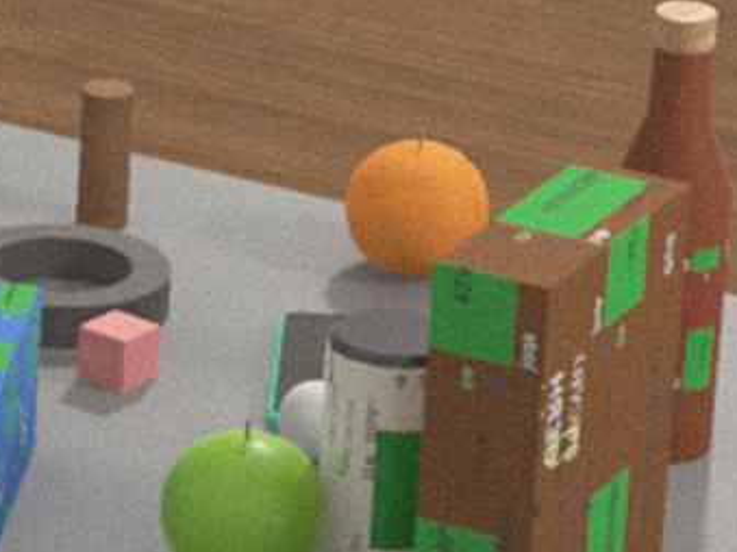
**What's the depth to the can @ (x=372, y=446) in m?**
3.19

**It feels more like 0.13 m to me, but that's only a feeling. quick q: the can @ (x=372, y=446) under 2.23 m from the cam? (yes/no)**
no

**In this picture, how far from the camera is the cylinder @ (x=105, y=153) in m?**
3.61

